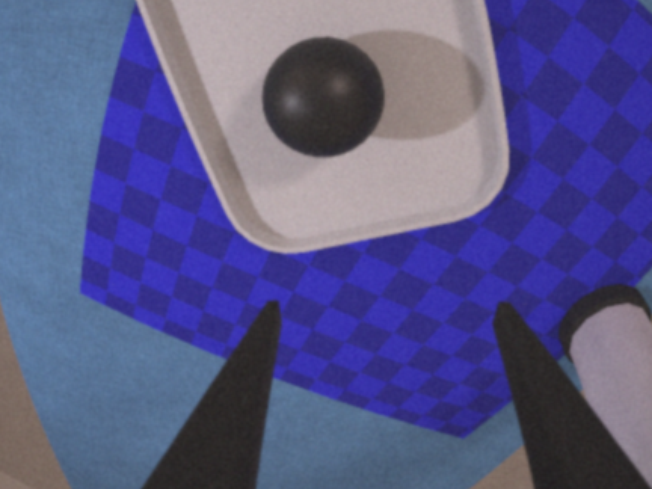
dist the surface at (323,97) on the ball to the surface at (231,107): 3.8 inches
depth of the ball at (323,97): 8 inches
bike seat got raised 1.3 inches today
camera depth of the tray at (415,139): 10.9 inches
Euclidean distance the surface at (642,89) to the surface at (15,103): 18.3 inches
